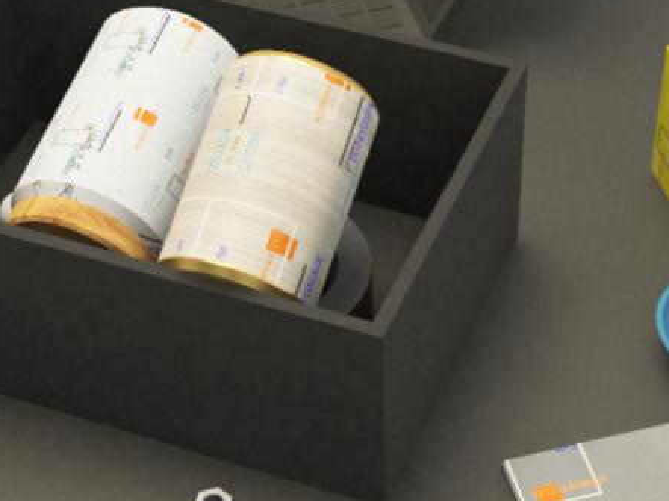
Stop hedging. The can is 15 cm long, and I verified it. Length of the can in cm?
15 cm
